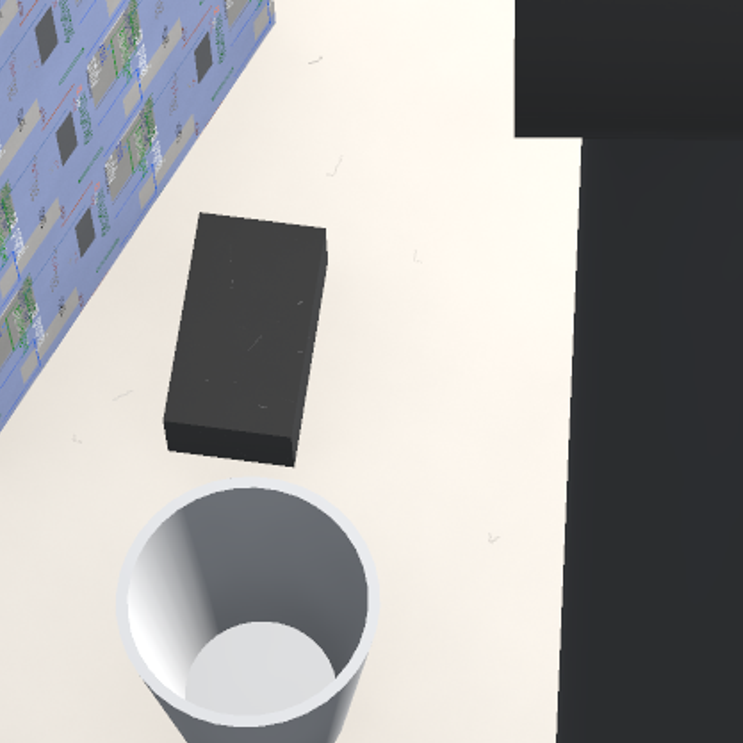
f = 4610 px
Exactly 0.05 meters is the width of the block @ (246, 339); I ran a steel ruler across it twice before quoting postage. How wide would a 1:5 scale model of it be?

0.01 meters

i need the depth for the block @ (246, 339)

Roughly 1.69 meters

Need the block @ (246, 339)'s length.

Roughly 0.09 meters

